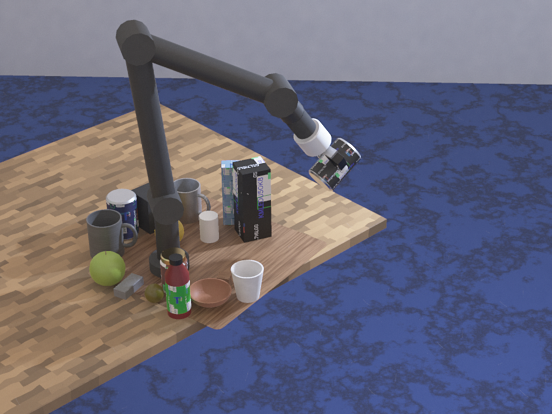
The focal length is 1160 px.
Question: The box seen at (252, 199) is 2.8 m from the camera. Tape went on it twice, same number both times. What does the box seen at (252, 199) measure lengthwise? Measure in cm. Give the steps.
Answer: Depth ≈ 280.0 cm, as given
Edges: (251, 158), (253, 240)
Size in pixels = √((253 − 251)² + (240 − 158)²) = 82 px
Physical size = depth × size in pixels / focal length = 280.0 × 82 / 1160 = 19.8 cm
